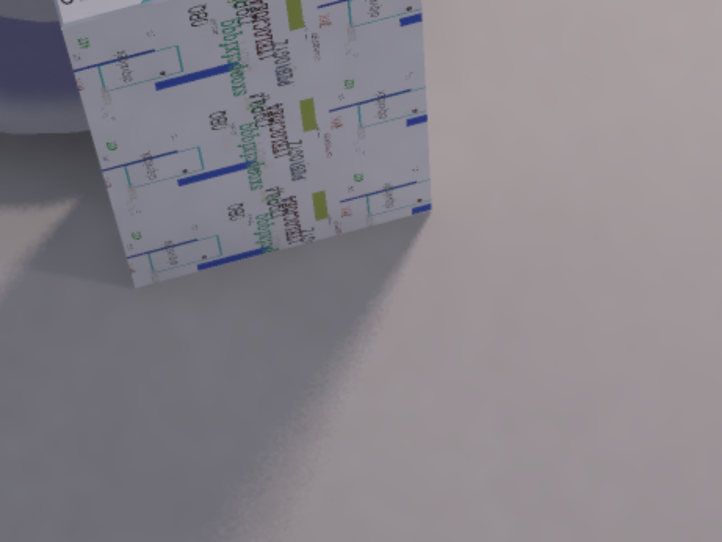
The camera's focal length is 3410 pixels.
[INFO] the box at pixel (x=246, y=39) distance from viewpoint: 0.86 m
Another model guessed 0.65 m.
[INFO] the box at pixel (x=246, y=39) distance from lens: 0.86 m
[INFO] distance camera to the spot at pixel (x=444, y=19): 1.03 m
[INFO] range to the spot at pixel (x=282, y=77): 0.89 m
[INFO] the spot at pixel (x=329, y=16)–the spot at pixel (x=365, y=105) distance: 0.06 m
